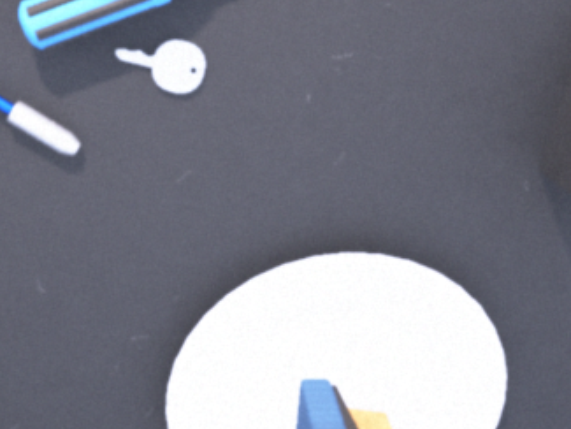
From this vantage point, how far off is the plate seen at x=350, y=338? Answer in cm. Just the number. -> 49
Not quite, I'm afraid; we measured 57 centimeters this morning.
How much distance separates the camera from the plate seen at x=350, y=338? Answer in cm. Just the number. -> 57
